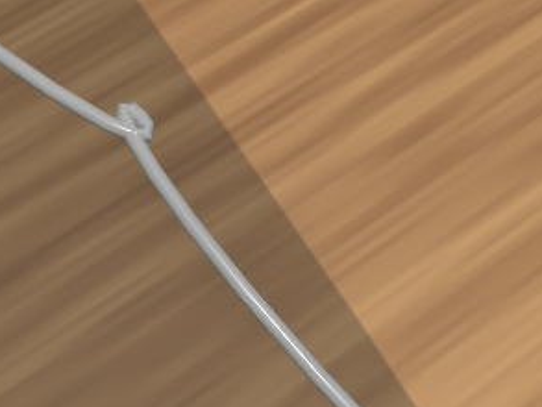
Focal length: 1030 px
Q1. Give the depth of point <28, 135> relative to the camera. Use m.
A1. ~0.193 m.

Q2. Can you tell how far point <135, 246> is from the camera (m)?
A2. ~0.19 m.

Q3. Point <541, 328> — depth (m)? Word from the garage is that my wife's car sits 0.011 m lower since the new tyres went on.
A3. ~0.199 m.

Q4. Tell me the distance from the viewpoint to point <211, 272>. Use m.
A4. ~0.191 m.

